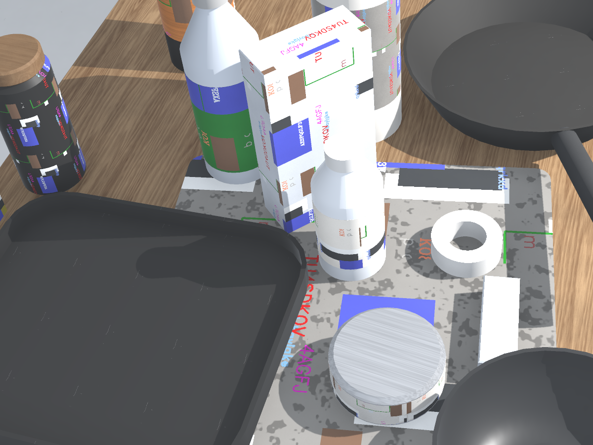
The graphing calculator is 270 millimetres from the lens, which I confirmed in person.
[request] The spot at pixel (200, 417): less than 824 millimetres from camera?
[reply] yes
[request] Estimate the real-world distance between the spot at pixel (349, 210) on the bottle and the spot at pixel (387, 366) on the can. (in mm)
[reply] Roughly 120 millimetres.
